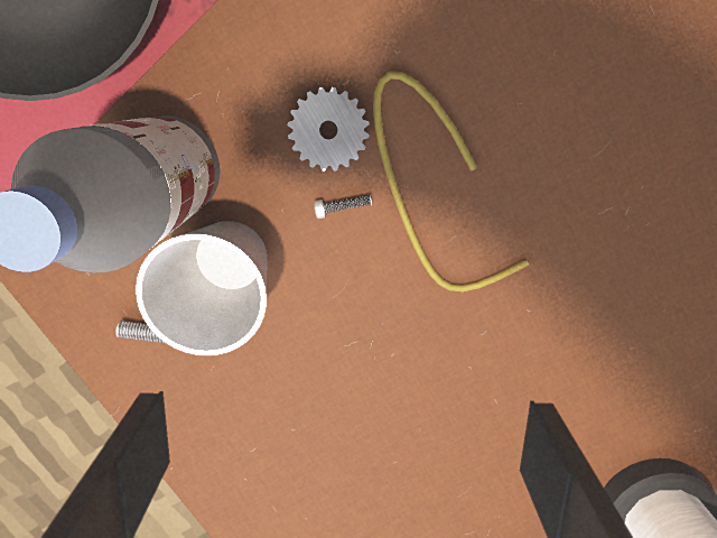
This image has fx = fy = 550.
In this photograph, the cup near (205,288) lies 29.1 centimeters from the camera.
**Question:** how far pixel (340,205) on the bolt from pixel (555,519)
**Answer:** 22.1 centimeters

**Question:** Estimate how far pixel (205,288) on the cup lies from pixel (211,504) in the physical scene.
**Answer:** 15 centimeters

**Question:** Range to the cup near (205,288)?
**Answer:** 29.1 centimeters

